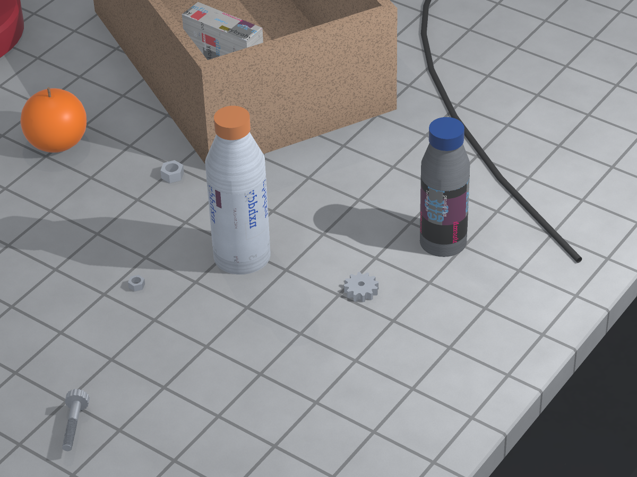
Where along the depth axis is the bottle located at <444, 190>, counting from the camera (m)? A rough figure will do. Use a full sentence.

Along the camera's viewing axis, the bottle located at <444, 190> is 1.5m out.

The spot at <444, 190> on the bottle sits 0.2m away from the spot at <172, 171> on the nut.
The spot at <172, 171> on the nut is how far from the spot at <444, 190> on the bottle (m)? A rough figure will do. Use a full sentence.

Measured in 3D, the distance from the spot at <444, 190> on the bottle to the spot at <172, 171> on the nut is 0.2m.

